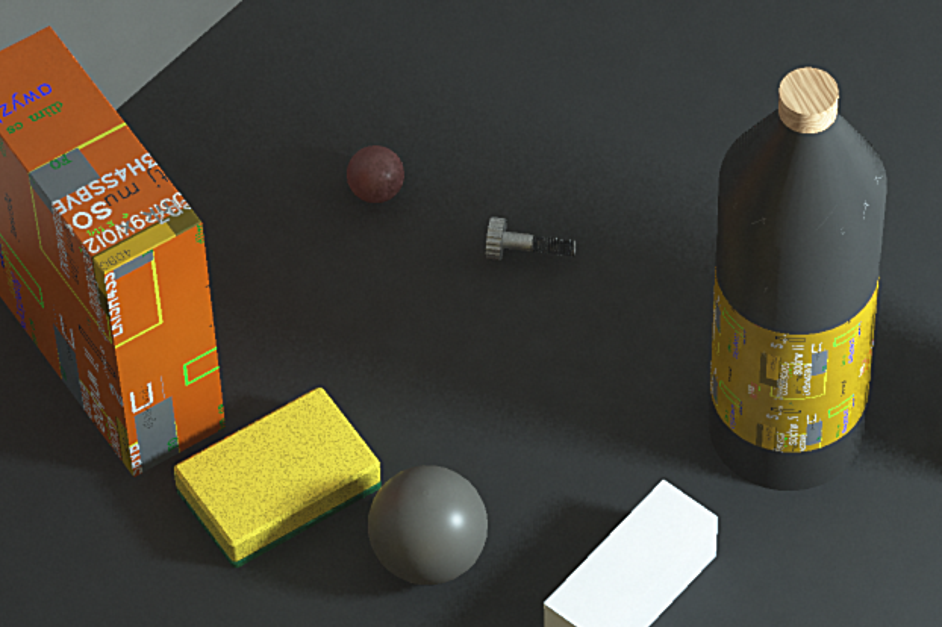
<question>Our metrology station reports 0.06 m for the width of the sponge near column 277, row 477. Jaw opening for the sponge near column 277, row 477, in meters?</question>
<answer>The sponge near column 277, row 477 measures 0.06 m across.</answer>
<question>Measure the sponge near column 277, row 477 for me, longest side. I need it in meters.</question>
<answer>The longest visible dimension of the sponge near column 277, row 477 is 0.09 m.</answer>
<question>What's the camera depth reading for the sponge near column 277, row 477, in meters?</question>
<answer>The range from the camera to the sponge near column 277, row 477 is 2.39 m.</answer>
